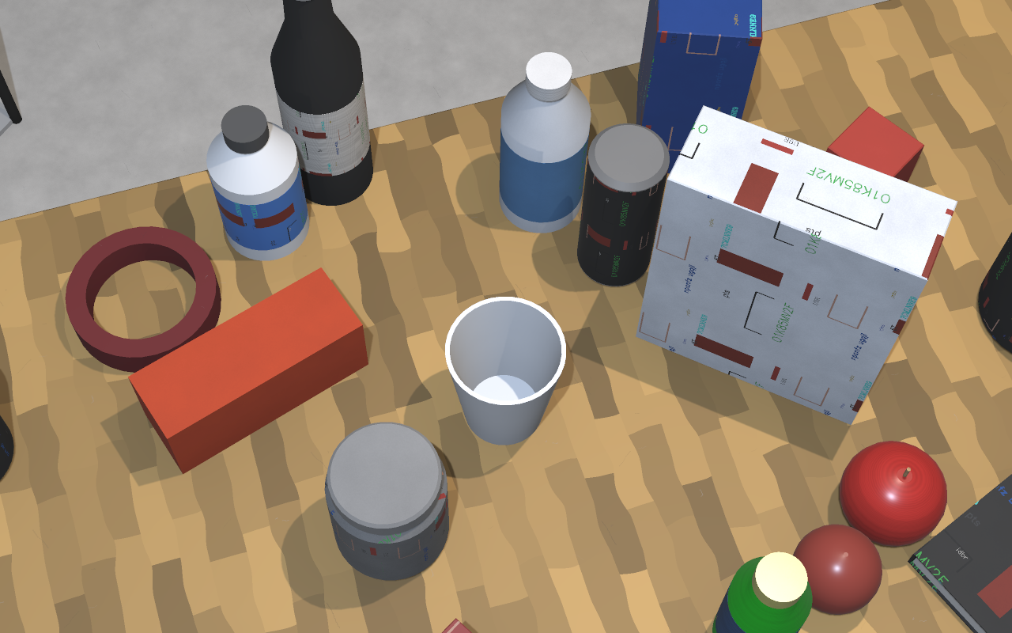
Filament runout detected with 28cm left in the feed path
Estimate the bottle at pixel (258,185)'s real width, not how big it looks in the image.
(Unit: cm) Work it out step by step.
Distance from the camera ≈ 104.2 cm
Edge pixels: (215, 194), (300, 171)
Size in pixels = √((300 − 215)² + (194 − 171)²) = 88 px
Focal length ≈ 1540 px
Actual size = distance from the camera × size in pixels / focal length = 104.2 × 88 / 1540 = 6.0 cm
